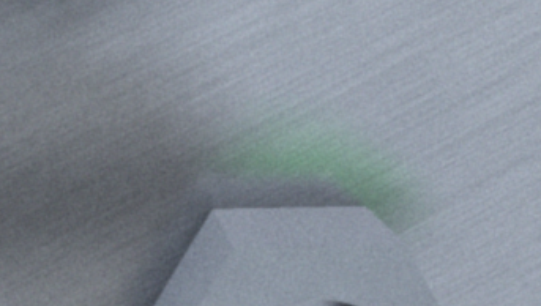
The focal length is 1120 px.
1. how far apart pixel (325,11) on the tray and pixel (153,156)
Between pixel (325,11) on the tray and pixel (153,156), the distance is 2.6 cm.
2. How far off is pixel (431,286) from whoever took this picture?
Pixel (431,286) has a depth from the camera of 13.9 cm.
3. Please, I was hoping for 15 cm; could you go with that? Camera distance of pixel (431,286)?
Along the camera's viewing axis, pixel (431,286) is 13.9 cm out.
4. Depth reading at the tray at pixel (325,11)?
Measured from the camera, the tray at pixel (325,11) is 13 cm away.
